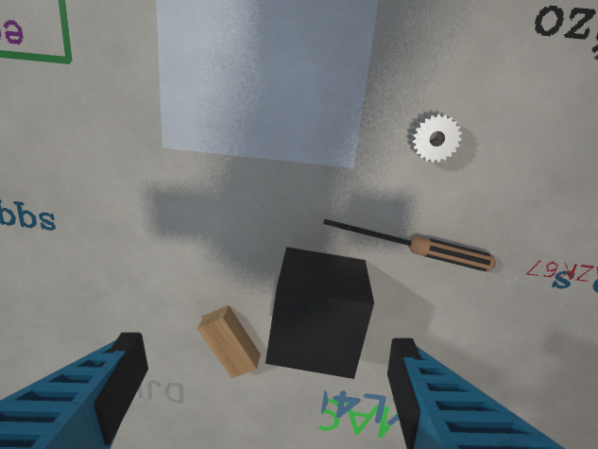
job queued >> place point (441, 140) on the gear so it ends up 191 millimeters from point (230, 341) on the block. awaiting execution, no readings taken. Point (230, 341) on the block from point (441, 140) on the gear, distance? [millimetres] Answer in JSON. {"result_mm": 179}
